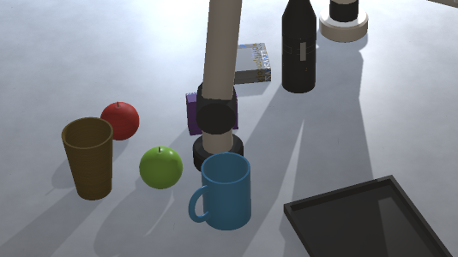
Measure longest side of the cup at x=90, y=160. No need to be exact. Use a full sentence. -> The span of the cup at x=90, y=160 along its longest direction is 13 cm.
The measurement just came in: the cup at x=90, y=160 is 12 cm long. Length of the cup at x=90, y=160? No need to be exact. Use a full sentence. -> The true length of the cup at x=90, y=160, not its pixel size, is 12 cm.
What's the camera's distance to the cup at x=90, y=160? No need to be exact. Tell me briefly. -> The camera depth at the cup at x=90, y=160 is 156 cm.
